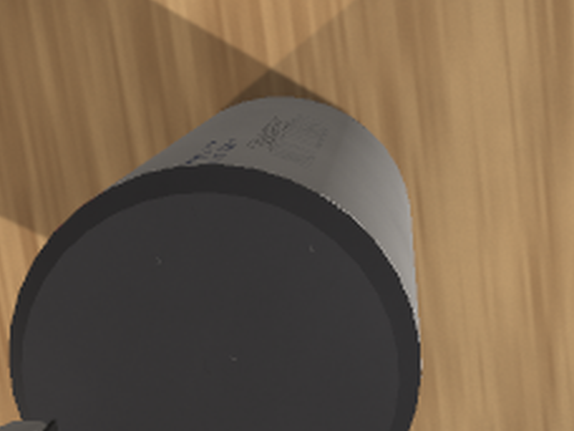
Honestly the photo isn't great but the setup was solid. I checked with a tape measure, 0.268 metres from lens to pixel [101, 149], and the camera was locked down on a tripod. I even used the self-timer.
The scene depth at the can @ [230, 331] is 0.158 metres.
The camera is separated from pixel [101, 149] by 0.268 metres.
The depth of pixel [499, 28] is 0.246 metres.
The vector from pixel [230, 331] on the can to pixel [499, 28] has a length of 0.133 metres.
